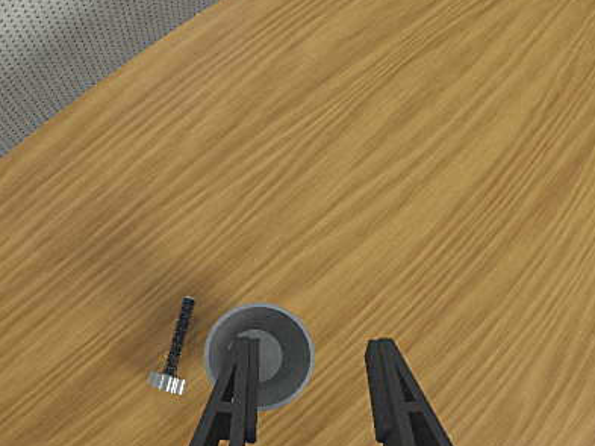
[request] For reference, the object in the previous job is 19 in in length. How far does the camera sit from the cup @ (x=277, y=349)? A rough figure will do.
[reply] 15 in or so.
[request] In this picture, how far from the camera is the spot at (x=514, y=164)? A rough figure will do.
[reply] About 18 in.
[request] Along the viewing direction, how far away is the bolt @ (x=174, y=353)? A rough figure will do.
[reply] The bolt @ (x=174, y=353) sits about 14 in away.
